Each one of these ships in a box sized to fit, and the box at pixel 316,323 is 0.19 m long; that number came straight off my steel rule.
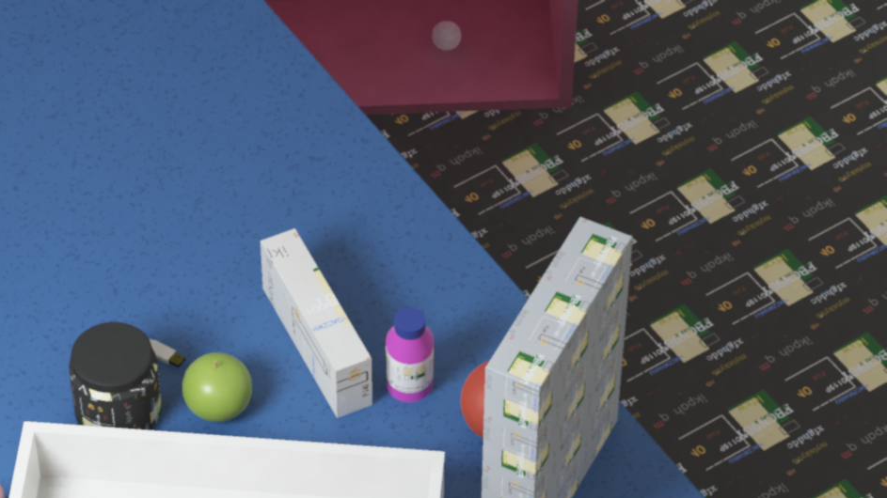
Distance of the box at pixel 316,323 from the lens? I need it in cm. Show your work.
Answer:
Physical span = 19.0 cm, as given
Endpoints: (268, 237), (365, 407)
Span in pixels = sqrt((365 - 268)**2 + (407 - 237)**2) = 196 px
Focal length ~ 3320 px
Distance = focal length * physical span / span in pixels = 3320 * 19.0 / 196 = 321.8 cm
